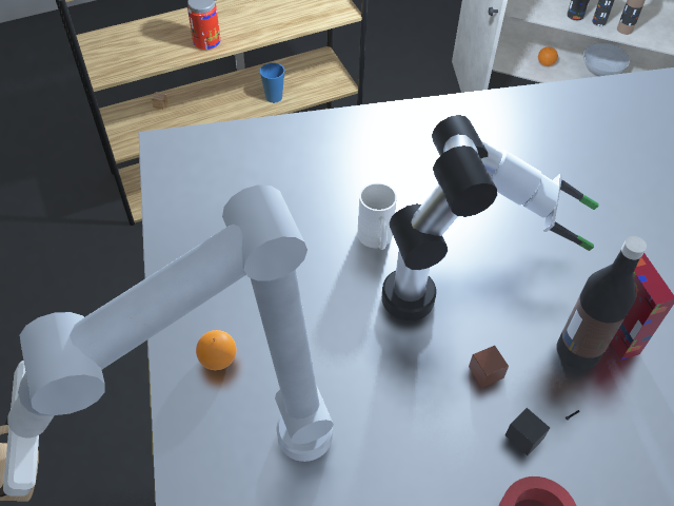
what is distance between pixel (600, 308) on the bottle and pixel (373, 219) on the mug Roughly 43 centimeters.
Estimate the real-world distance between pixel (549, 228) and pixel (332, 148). Looks like 51.7 centimeters.
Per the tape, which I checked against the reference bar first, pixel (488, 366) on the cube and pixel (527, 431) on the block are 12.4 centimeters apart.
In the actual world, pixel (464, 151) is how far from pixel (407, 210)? 14.2 centimeters
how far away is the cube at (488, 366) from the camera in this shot That's 124.8 centimeters.
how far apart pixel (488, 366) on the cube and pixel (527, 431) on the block 12.4 centimeters
